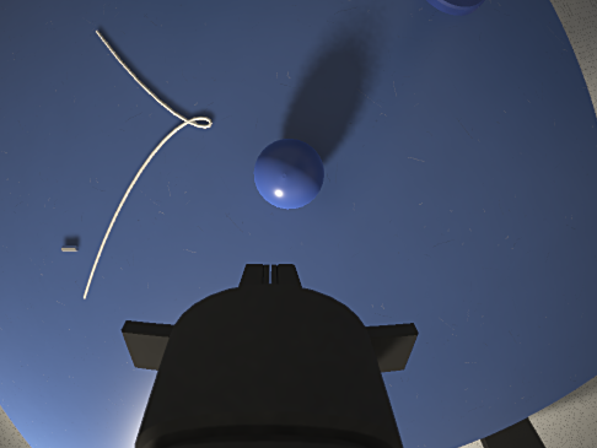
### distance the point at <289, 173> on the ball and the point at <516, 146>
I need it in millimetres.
275

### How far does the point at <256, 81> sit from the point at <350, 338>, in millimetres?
327

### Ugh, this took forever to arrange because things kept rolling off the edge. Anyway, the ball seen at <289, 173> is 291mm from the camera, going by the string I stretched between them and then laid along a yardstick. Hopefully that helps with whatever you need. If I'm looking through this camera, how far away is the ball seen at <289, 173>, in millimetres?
291

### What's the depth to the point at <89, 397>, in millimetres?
487

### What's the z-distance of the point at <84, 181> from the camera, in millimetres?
390

